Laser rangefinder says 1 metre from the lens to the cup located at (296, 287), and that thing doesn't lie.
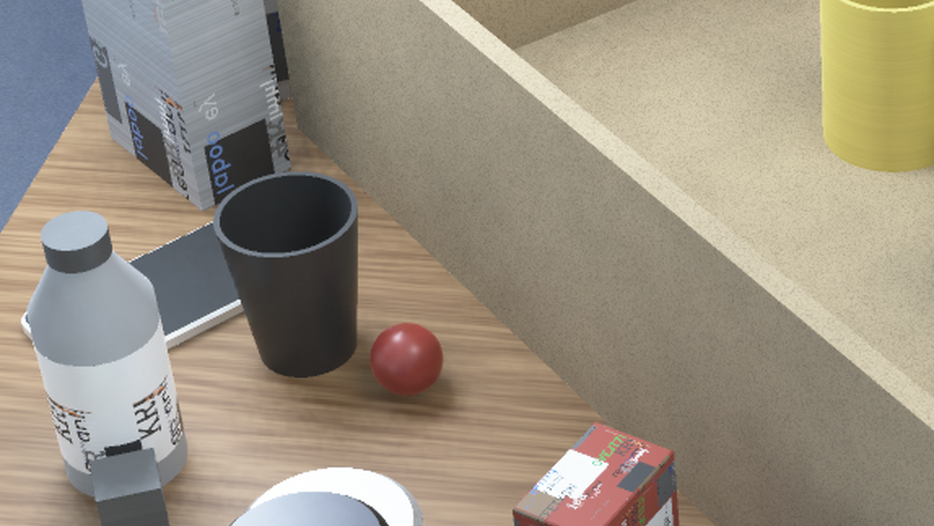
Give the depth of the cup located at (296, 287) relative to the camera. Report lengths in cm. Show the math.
Depth ≈ 100.0 cm (given)
So the depth is 100.0 cm.
